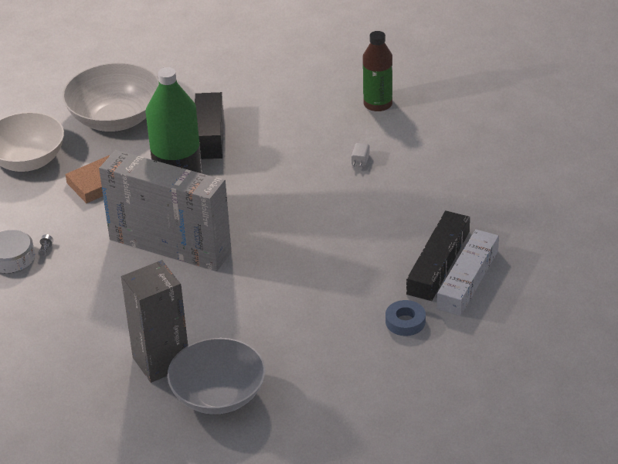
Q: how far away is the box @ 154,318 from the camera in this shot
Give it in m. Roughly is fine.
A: 2.6 m.
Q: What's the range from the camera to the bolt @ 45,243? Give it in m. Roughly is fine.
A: 3 m.
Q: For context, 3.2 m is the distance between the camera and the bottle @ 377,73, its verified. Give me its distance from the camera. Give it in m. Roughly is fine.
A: 3.2 m.
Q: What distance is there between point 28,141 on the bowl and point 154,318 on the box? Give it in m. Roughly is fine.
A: 0.7 m.
